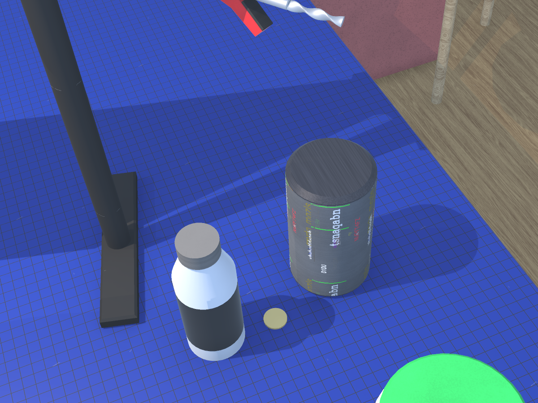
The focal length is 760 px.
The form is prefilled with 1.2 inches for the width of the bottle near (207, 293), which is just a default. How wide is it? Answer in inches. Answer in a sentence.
The span of the bottle near (207, 293) from edge to edge is 1.7 inches.
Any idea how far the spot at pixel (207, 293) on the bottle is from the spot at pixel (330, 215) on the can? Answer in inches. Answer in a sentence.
A string stretched from the spot at pixel (207, 293) on the bottle to the spot at pixel (330, 215) on the can would measure 4 inches.
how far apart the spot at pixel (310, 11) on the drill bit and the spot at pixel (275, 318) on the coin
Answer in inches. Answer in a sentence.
Going straight from the spot at pixel (310, 11) on the drill bit to the spot at pixel (275, 318) on the coin covers 9.4 inches.
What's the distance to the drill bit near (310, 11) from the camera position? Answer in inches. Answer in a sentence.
The distance between the lens and the drill bit near (310, 11) is 20.2 inches.
